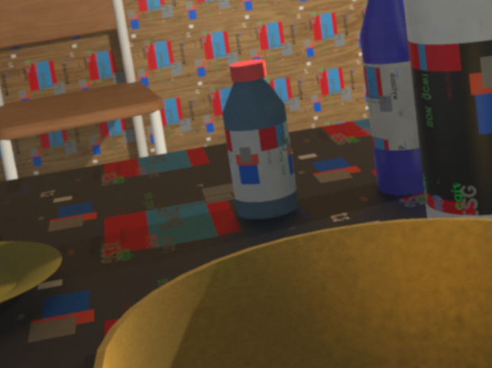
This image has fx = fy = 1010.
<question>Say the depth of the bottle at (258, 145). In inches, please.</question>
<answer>33.1 inches.</answer>
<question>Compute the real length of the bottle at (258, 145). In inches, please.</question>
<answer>5.3 inches.</answer>
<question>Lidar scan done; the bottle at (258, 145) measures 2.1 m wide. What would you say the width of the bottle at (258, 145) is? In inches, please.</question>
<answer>Roughly 2.1 inches. The 2.1 m figure must have the wrong number or unit.</answer>
